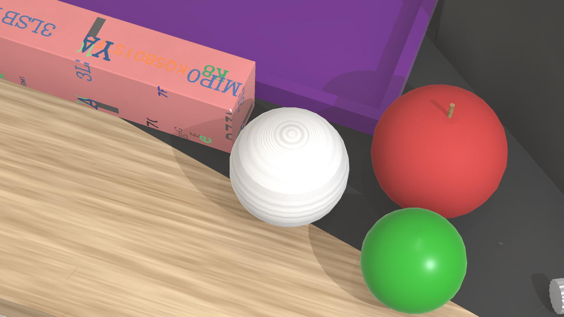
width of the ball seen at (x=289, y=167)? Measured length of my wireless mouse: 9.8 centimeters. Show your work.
Distance from the camera ≈ 58.0 cm
Opposite edges: (229, 167), (349, 167)
Size in the image = 349 − 229 = 120 px
Focal length ≈ 1070 px
Real size = distance from the camera × size in the image ÷ focal length = 58.0 × 120 ÷ 1070 = 6.5 cm
